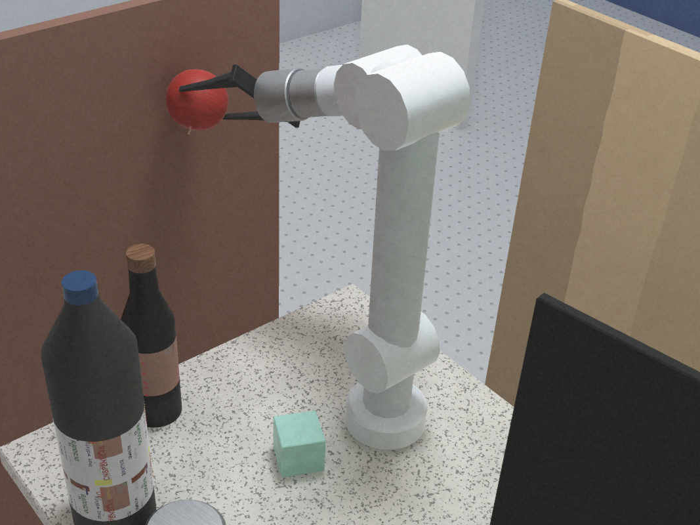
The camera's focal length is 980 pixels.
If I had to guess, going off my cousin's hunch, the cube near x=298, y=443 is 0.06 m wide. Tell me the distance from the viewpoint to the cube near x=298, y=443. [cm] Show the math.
True span ≈ 5.9 cm
Endpoints: (273, 447), (324, 439)
Span in pixels = √((324 - 273)² + (447 - 439)²) = 52 px
Distance = focal length · true span / span in pixels = 980 · 5.9 / 52 = 111.2 cm
